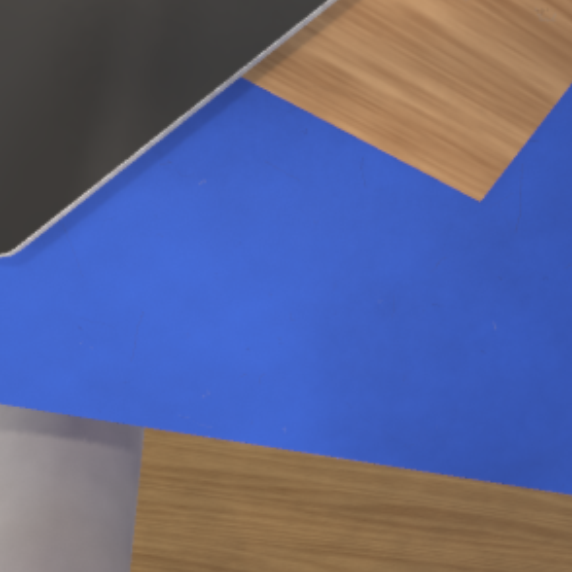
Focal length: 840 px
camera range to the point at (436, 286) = 0.289 m.
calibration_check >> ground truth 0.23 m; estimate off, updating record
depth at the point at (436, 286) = 0.23 m.
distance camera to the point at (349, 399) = 0.25 m.
